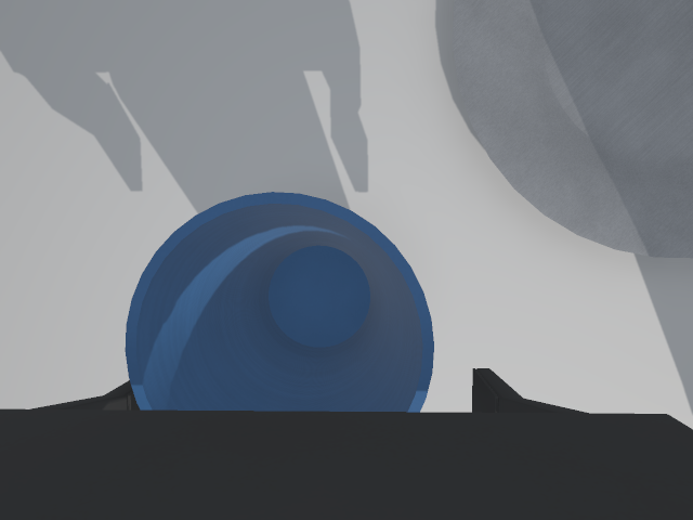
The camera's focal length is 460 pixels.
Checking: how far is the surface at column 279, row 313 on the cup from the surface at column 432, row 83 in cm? ~13.9 cm
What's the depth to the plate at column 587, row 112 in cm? ~22.2 cm
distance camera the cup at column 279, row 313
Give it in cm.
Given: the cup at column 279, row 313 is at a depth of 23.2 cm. 23.2 cm
